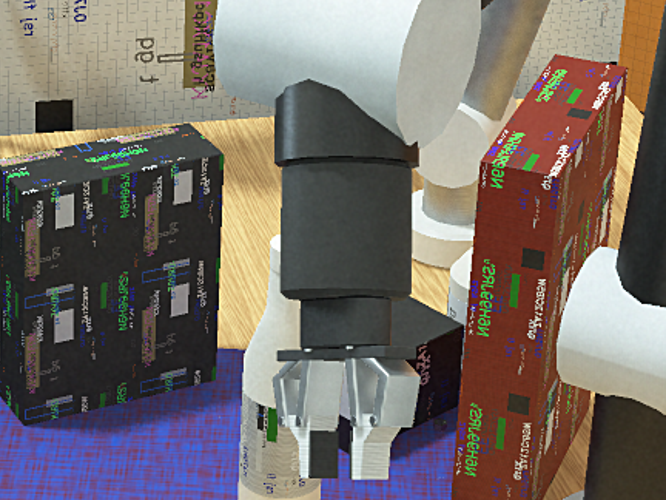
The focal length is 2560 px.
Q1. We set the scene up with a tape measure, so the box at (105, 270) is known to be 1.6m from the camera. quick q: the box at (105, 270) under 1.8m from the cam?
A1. yes

